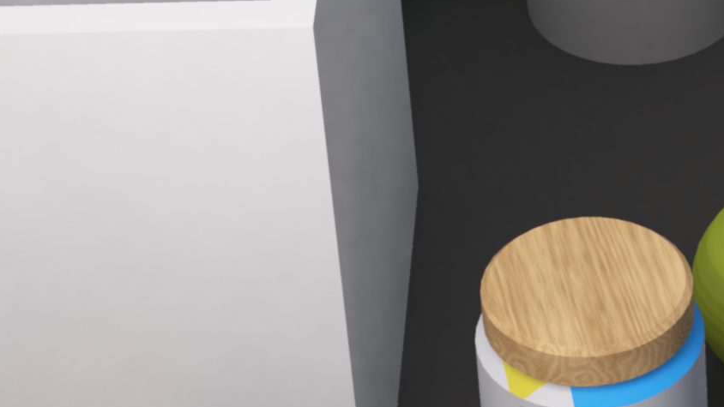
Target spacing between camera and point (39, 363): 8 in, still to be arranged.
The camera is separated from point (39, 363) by 46 in.
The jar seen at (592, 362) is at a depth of 45 in.
